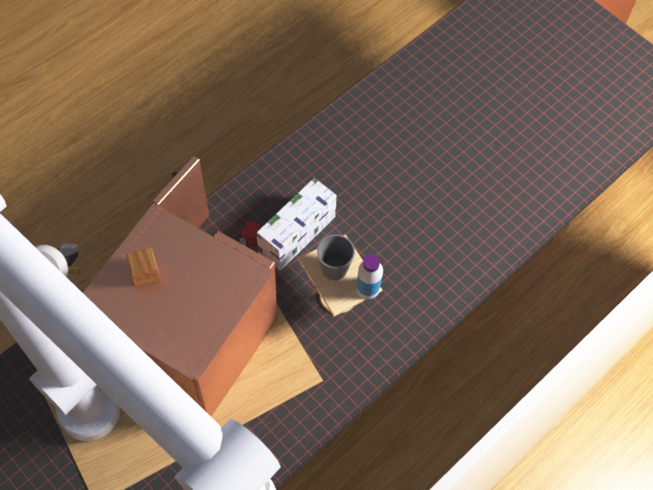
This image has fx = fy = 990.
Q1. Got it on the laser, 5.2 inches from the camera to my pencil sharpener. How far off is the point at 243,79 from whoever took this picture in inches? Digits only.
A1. 123.1

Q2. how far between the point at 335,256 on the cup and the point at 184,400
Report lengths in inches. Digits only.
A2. 30

